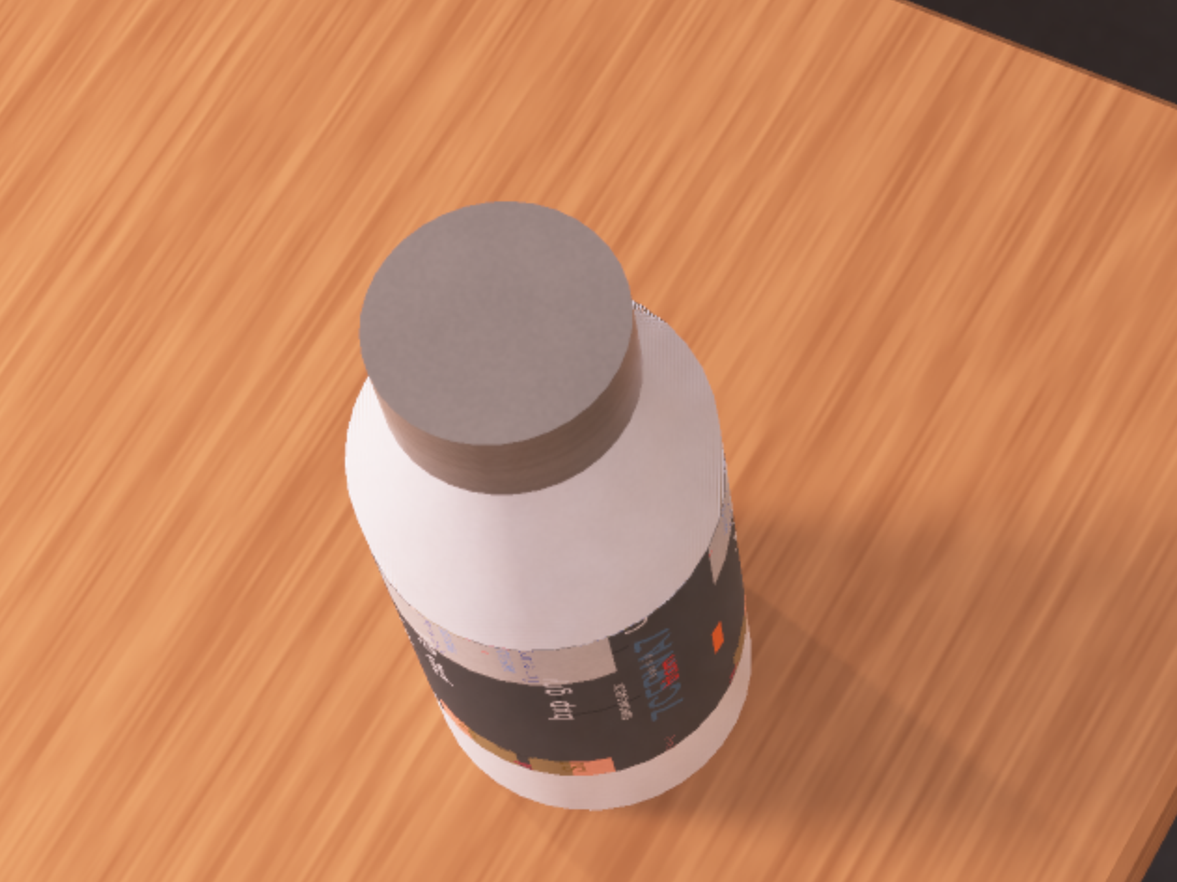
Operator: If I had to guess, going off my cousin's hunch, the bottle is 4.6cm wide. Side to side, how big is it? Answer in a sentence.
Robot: Width-wise, the bottle comes in at 4.3cm.
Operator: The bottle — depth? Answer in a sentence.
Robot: The camera depth at the bottle is 31cm.
